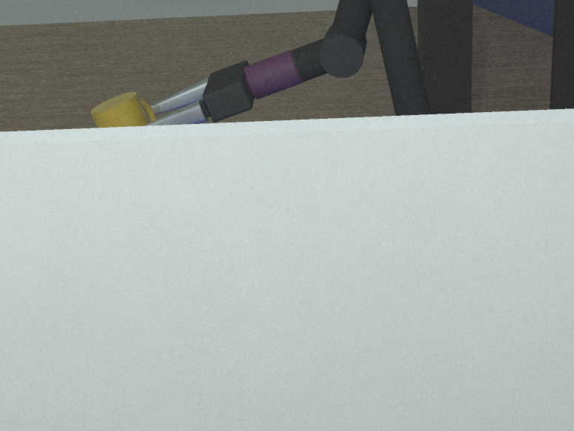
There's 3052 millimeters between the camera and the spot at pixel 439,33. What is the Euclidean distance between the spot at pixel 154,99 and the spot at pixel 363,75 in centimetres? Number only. 81.3
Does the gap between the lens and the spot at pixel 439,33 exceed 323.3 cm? no
